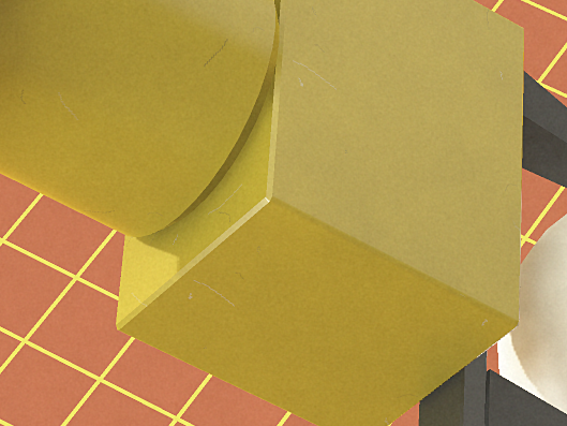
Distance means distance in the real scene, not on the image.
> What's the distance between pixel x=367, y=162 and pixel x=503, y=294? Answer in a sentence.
A straight line from pixel x=367, y=162 to pixel x=503, y=294 would be 3.5cm long.
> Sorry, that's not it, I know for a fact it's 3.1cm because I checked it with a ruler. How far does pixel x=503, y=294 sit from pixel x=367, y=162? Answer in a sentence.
The vector from pixel x=367, y=162 to pixel x=503, y=294 has a length of 3.1cm.
